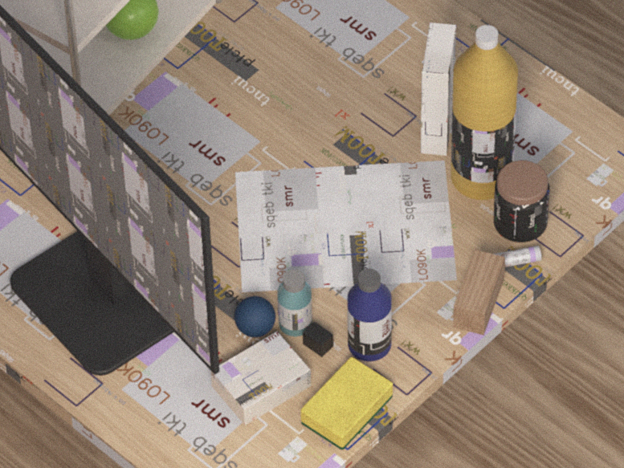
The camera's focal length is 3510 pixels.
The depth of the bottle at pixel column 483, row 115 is 15.7 ft.
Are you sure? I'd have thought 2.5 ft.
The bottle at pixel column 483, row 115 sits 15.7 ft from the camera.
